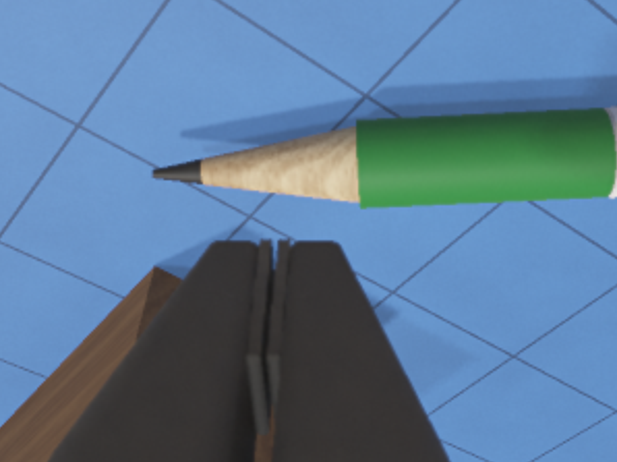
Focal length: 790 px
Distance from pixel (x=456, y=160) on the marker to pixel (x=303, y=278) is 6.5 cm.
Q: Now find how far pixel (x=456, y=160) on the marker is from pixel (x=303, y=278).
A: 6.5 cm.
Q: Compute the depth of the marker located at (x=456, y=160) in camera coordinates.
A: Around 15.2 cm.
